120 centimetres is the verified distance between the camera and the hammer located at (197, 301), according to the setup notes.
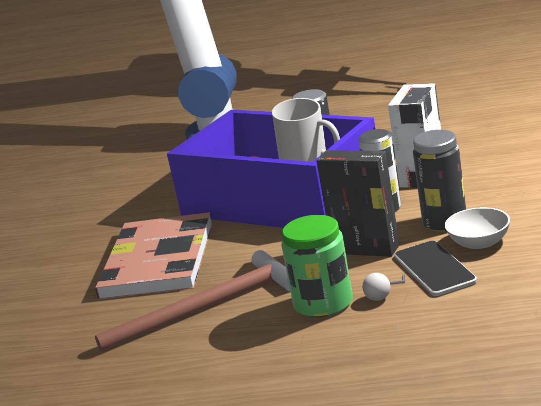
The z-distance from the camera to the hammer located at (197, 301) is 120 centimetres.
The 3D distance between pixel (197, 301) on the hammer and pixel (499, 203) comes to 38 centimetres.
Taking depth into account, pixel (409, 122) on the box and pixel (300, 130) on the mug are 13 centimetres apart.
